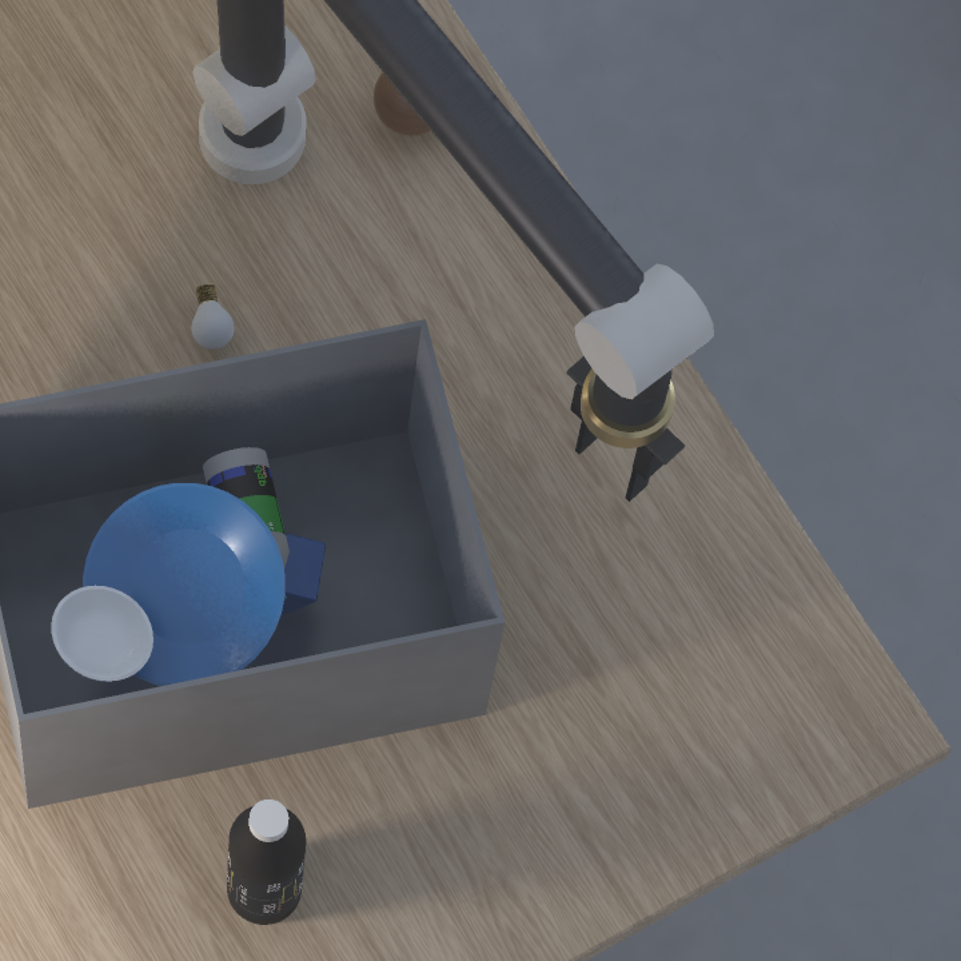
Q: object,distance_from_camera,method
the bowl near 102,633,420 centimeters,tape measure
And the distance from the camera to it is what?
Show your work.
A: Depth ≈ 420.0 cm (given)
No estimate is needed, so the answer is 420.0 cm.
